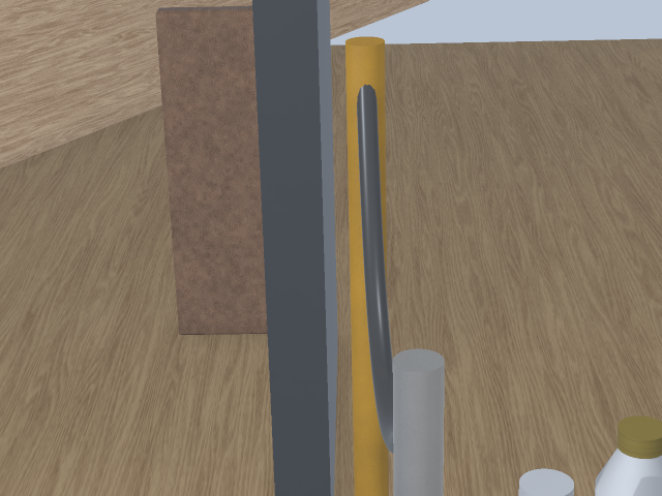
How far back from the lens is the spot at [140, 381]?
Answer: 2.66 metres.
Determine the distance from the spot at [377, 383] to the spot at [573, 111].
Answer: 3.78 metres.
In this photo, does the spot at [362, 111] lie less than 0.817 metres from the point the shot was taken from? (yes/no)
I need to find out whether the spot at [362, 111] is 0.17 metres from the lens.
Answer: Yes.
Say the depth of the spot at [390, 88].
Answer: 4.559 metres.
